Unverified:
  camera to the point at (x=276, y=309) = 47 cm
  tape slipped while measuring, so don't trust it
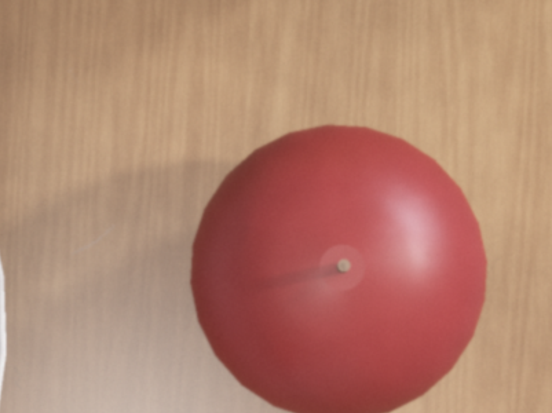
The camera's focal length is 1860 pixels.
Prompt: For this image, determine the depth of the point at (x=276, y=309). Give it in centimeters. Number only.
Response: 39.4

